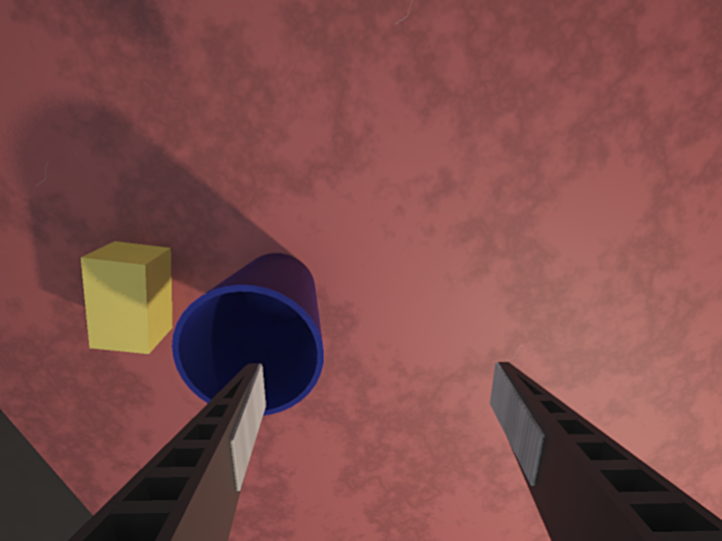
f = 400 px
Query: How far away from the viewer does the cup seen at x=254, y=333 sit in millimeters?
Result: 248mm.
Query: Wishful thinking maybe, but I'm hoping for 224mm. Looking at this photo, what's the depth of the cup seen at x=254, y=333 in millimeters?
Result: 248mm.
